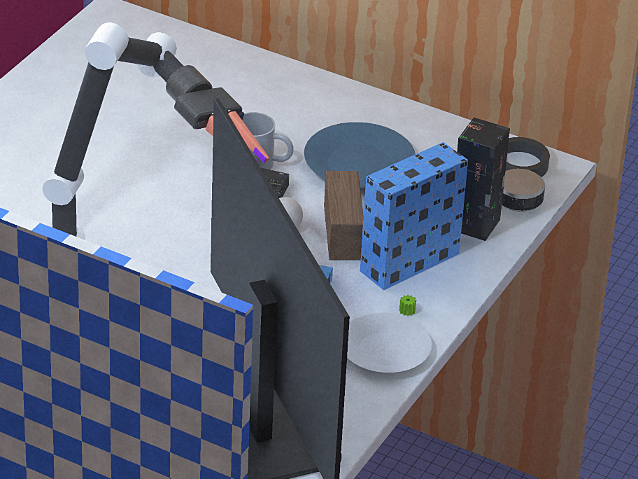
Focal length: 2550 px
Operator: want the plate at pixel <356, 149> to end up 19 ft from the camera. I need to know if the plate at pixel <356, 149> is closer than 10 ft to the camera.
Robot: no
